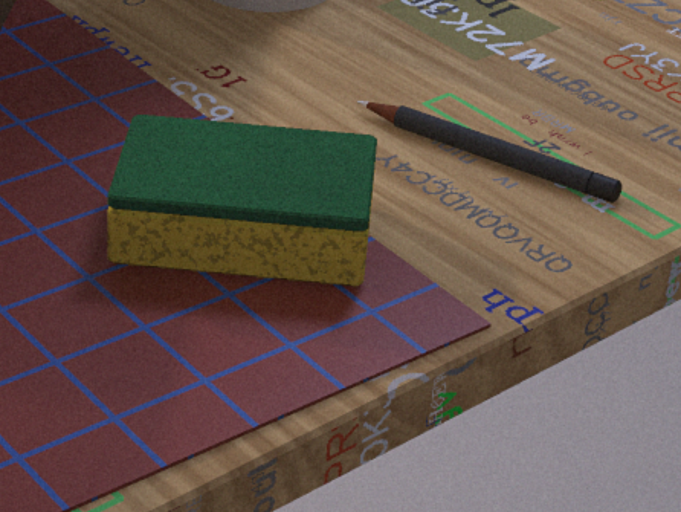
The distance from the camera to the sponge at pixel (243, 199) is 74 cm.
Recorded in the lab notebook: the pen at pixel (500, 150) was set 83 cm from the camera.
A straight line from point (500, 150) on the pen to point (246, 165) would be 13 cm long.
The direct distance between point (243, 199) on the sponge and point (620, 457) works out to 126 cm.
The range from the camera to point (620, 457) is 194 cm.
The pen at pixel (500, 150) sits 83 cm from the camera.
